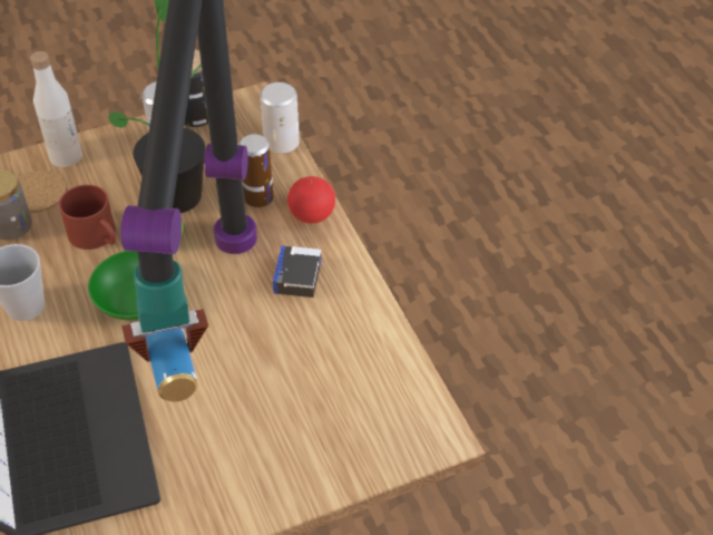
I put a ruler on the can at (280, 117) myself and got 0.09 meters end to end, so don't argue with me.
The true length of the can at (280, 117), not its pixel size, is 0.09 meters.
